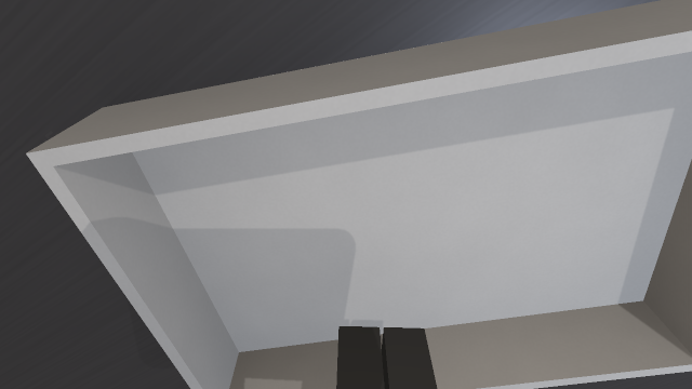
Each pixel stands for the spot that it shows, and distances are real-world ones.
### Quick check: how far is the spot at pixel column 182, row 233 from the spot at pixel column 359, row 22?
7.6 cm

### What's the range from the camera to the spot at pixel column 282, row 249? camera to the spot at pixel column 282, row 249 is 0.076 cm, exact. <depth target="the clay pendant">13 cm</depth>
It looks closer to 11.3 cm, so I'd double-check that 0.076 cm.

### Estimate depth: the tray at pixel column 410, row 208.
10.5 cm

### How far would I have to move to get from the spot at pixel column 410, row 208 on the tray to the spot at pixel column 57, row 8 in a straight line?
9.5 cm

